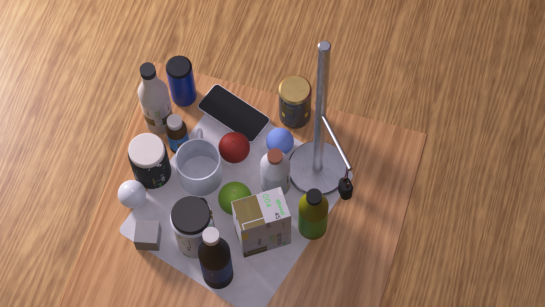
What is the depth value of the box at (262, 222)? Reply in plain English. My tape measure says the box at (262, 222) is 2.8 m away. The stated value is 2.8 m.
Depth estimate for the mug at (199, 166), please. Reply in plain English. That's 3.08 m.
